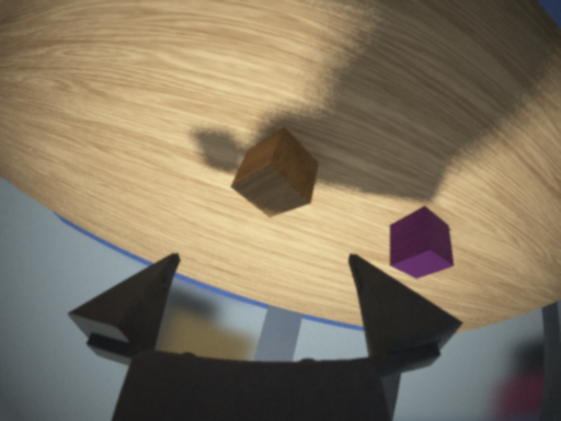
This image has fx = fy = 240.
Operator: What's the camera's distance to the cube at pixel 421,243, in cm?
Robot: 14
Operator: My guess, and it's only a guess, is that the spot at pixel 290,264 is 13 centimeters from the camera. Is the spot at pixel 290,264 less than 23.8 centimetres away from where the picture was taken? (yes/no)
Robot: No.
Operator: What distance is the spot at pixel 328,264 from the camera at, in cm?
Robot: 26.2
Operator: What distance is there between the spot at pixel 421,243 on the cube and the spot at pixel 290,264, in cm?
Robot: 17.1
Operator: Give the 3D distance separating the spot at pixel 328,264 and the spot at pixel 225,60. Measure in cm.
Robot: 22.3
